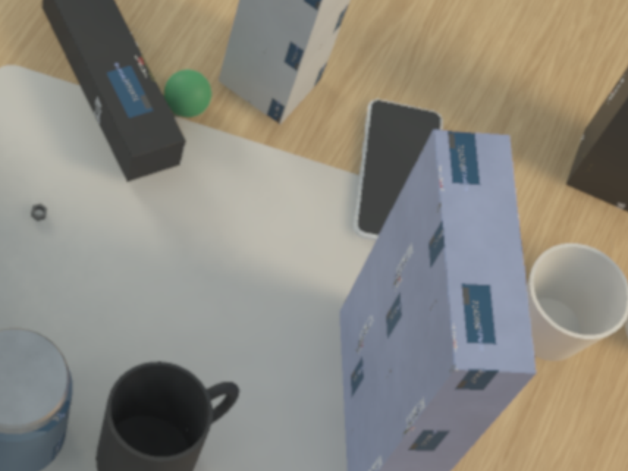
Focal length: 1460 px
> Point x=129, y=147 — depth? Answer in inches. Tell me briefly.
Around 48.8 inches.
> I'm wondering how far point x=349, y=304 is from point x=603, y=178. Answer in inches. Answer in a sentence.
They're about 11.2 inches apart.
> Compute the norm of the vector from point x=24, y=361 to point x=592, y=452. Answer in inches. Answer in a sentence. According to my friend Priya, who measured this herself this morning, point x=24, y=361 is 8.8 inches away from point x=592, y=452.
You said it's 8.8 inches.
